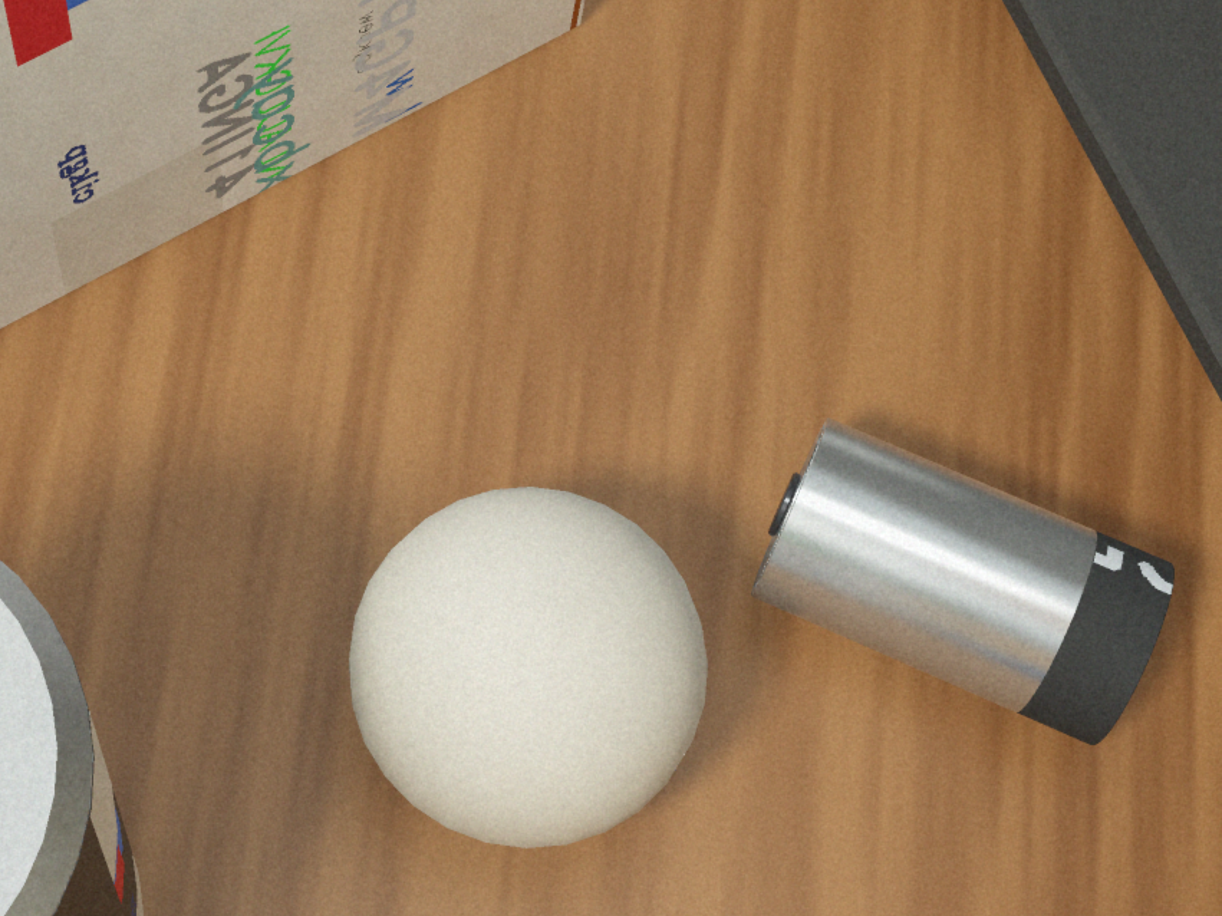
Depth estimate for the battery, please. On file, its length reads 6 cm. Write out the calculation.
Real size = 6.0 cm (as stated)
Opposite edges: (779, 503), (1147, 661)
Apparent size = sqrt((1147 - 779)**2 + (661 - 503)**2) = 400 px
Focal length ~ 2450 px
Depth = focal length * real size / apparent size = 2450 * 6.0 / 400 = 36.8 cm
